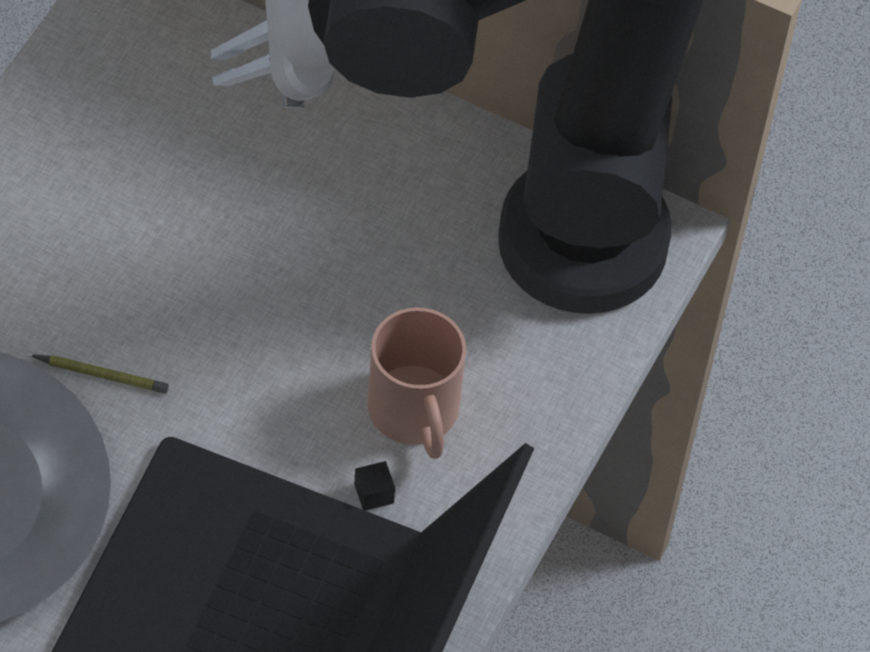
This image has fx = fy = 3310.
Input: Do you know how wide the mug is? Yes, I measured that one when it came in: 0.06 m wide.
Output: 0.06 m
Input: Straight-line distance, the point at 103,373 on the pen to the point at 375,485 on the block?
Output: 0.2 m
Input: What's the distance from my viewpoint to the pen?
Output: 2.2 m
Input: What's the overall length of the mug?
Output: 0.09 m
